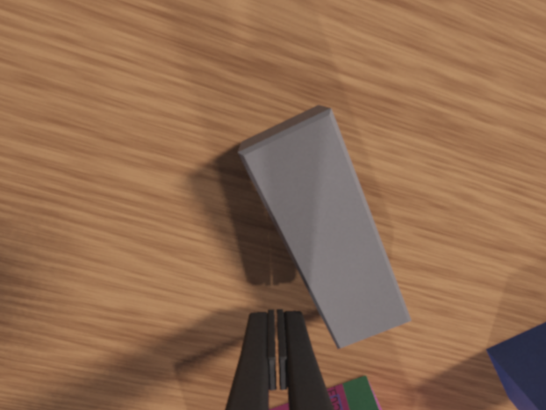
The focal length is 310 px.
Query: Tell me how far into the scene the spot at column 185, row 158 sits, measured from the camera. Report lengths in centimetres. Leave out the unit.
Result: 9.4
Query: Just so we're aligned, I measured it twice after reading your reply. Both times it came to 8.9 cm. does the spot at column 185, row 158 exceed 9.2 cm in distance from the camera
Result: No.
